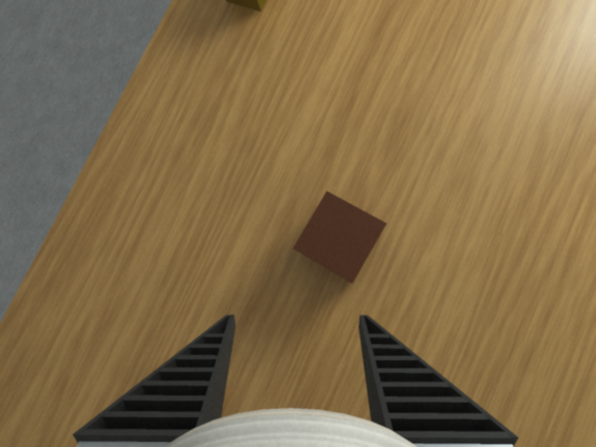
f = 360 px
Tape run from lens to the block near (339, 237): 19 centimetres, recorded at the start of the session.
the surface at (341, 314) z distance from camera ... 21.9 centimetres
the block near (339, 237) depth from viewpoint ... 19 centimetres
